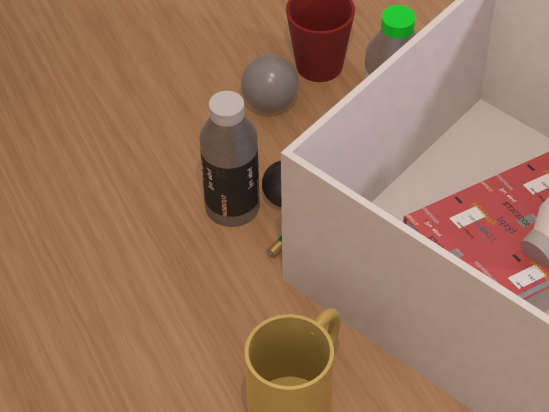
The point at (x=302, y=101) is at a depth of 134 centimetres.
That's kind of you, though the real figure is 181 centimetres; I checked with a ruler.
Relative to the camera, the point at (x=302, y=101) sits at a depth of 181 centimetres.
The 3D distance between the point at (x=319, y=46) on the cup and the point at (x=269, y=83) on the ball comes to 9 centimetres.
